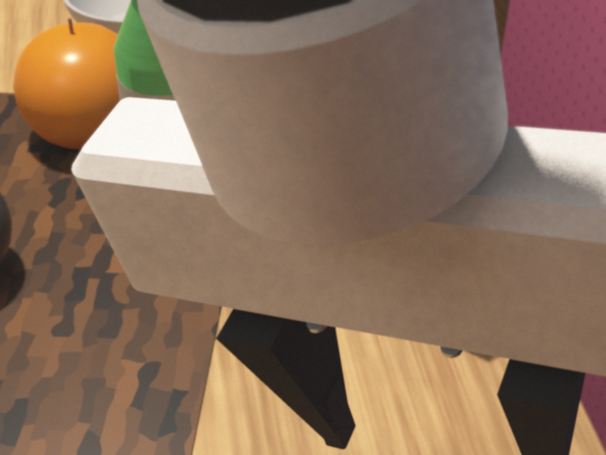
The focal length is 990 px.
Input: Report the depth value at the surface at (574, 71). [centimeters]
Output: 83.3 centimetres
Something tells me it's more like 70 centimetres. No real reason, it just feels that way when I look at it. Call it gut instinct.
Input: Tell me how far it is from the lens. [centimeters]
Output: 83.3 centimetres
